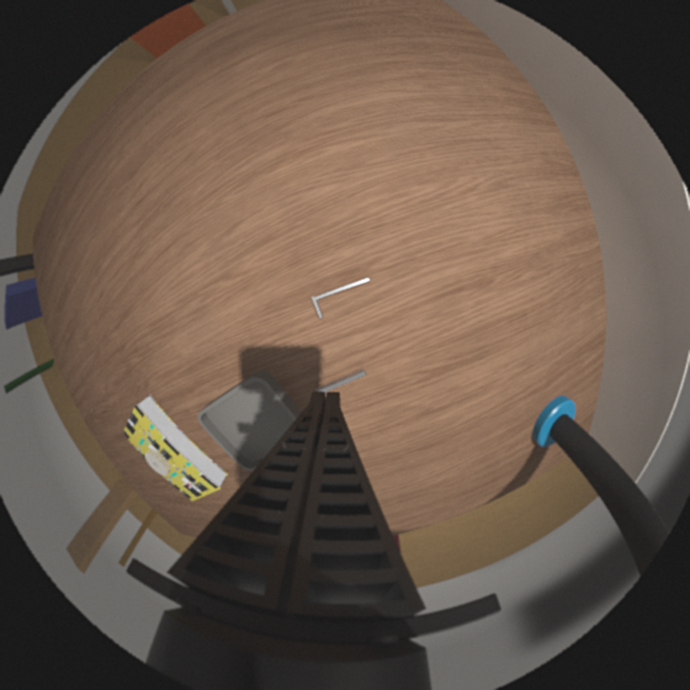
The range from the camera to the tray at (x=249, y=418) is 26.5 cm.
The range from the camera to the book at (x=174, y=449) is 25.8 cm.
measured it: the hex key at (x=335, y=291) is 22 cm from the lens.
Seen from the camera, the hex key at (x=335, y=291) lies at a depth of 22 cm.
